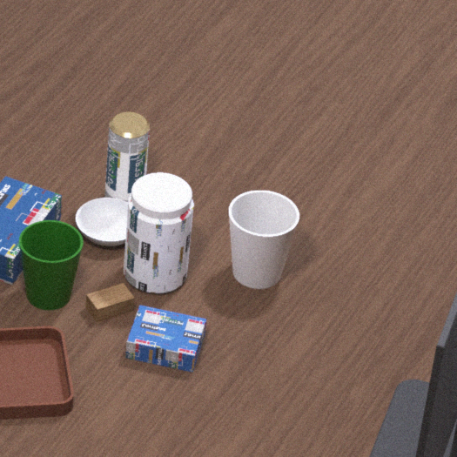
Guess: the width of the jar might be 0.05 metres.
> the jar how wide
~0.08 metres.
